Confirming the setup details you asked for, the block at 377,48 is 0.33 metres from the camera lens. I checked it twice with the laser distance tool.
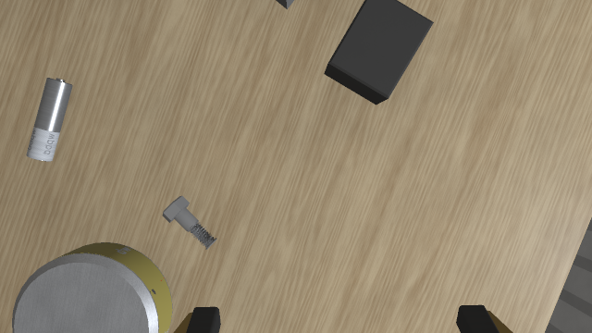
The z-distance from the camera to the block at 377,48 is 0.33 metres.
